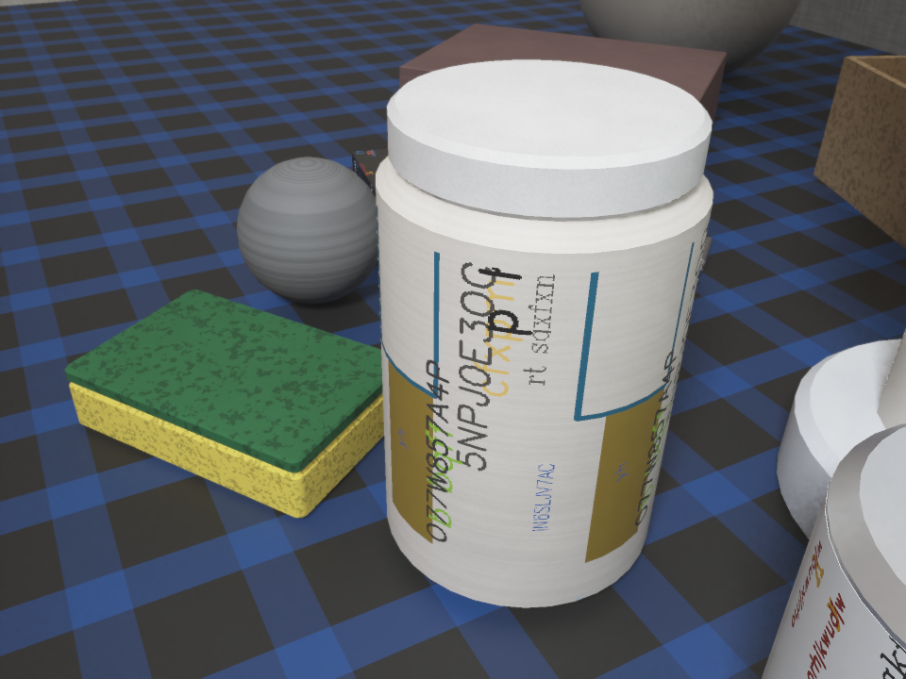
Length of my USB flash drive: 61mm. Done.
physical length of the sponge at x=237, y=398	109mm.
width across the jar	80mm.
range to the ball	359mm.
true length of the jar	155mm.
